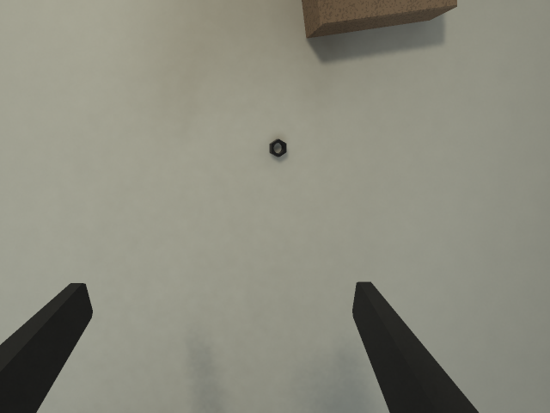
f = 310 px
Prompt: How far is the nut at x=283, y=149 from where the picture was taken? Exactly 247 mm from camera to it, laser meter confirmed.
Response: 247 mm

